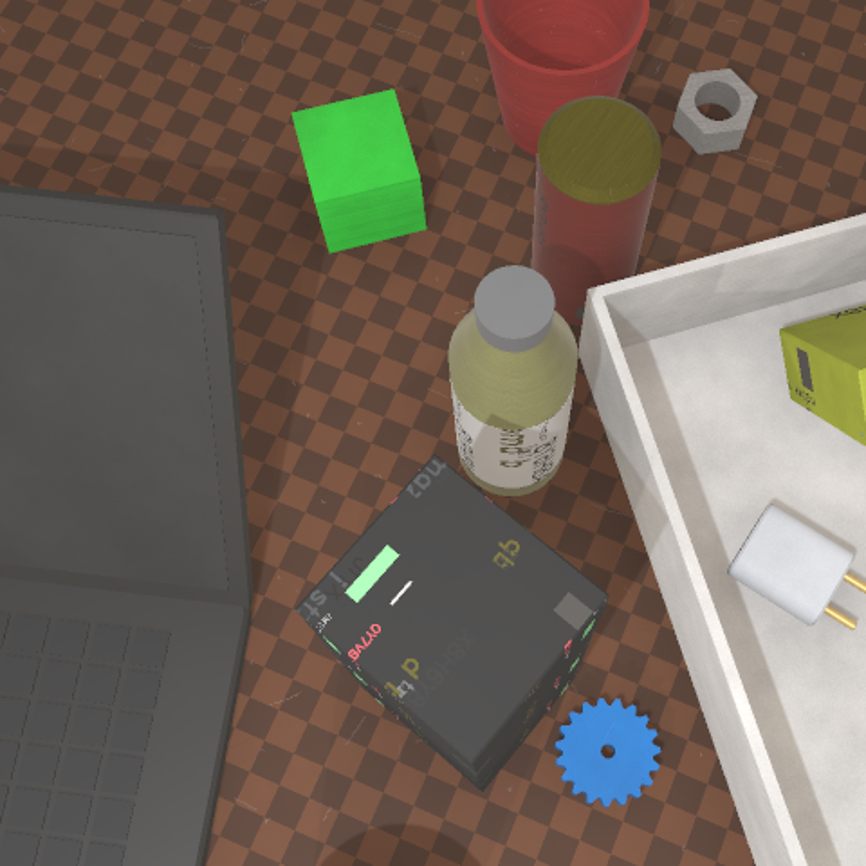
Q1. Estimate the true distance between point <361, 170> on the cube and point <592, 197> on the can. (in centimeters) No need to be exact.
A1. 15 cm

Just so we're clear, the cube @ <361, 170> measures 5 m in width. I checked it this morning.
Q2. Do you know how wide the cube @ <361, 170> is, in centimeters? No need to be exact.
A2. It looks closer to 5 cm, so I'd double-check that 5 m.

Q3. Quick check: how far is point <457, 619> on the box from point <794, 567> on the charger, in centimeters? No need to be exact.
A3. 24 cm

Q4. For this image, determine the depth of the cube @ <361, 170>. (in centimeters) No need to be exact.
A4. 60 cm

